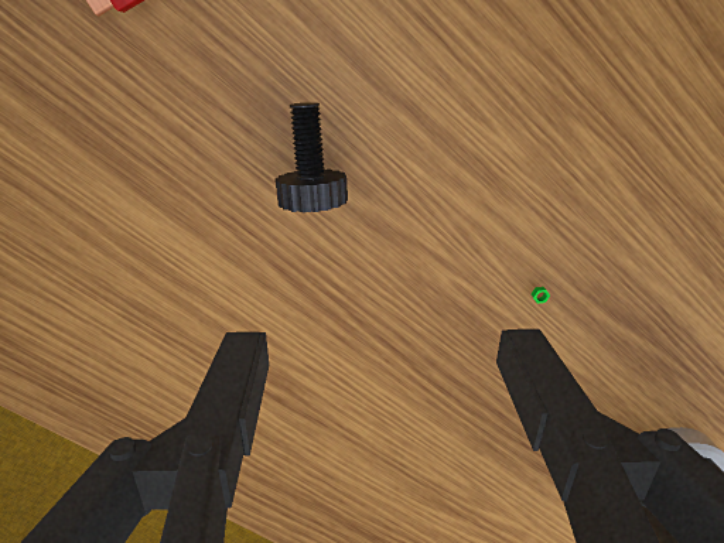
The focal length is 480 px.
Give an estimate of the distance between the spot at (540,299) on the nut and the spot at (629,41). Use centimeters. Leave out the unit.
15.6
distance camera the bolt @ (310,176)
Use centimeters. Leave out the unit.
25.5
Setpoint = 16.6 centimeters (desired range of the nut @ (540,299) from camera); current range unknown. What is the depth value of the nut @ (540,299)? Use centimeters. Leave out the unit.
32
